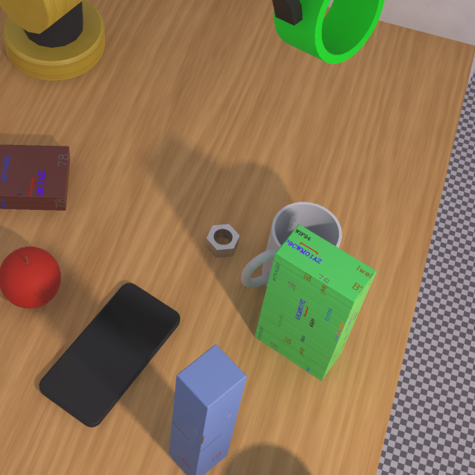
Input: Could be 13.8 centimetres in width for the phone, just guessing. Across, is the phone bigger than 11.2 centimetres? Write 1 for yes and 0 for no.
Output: 0
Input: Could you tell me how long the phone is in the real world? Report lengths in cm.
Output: 15.4
